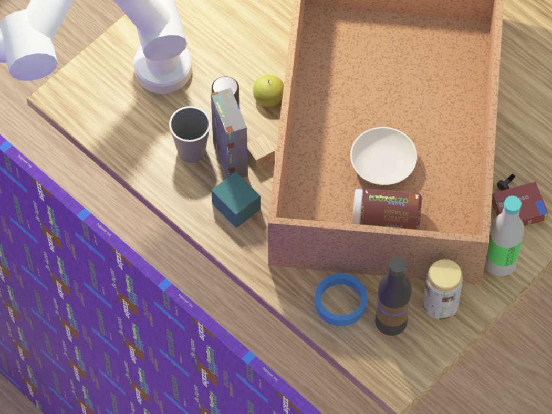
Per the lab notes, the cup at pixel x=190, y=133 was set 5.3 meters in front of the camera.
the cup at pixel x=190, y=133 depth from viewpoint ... 5.3 meters
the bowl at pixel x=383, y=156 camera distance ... 5.3 meters
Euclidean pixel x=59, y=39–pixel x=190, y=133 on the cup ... 1.5 meters
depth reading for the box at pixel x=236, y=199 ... 5.2 meters
